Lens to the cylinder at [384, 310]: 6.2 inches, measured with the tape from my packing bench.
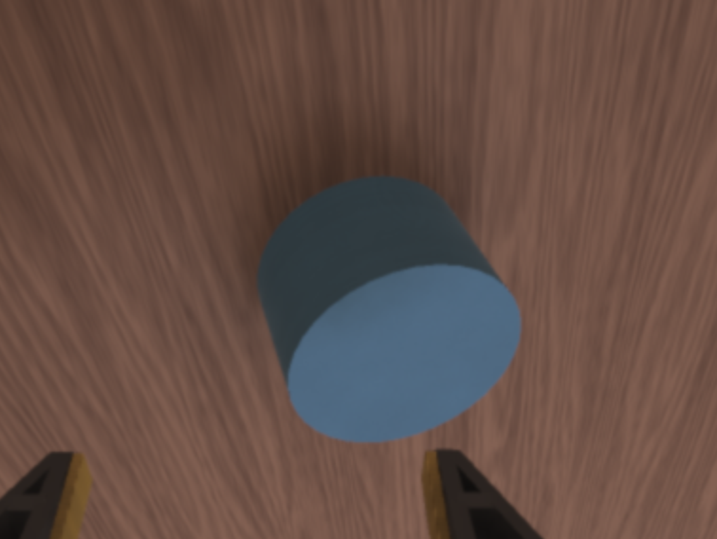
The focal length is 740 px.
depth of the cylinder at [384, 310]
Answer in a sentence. The distance from the camera to the cylinder at [384, 310] is 6.2 inches.
